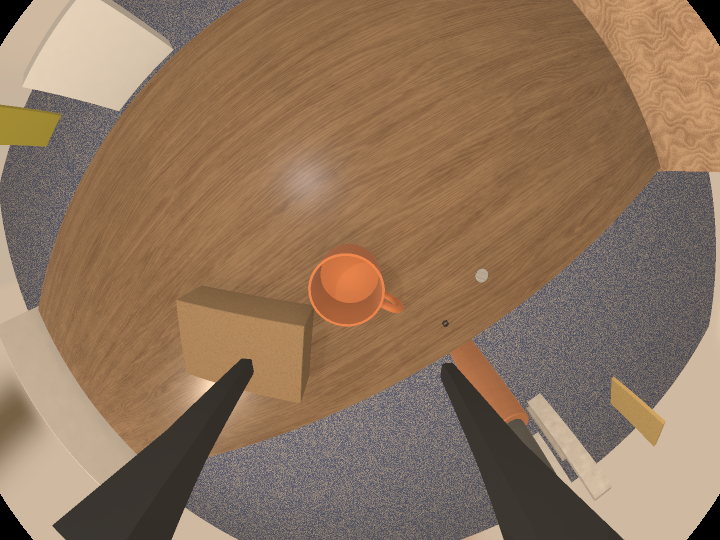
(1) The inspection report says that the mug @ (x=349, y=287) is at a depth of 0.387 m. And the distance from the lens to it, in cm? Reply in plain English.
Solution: According to the information above, 38.7 centimeters.
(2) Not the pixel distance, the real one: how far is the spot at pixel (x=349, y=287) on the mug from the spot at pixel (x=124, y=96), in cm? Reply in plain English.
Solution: Straight line: 213.3 centimeters.
